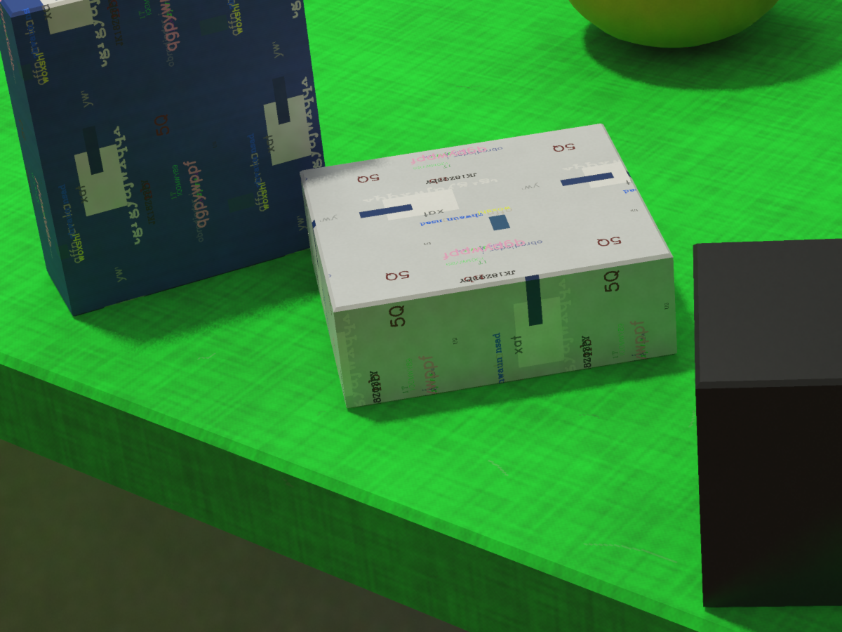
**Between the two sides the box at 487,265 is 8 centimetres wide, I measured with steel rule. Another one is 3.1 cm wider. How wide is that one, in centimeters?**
11.1 cm

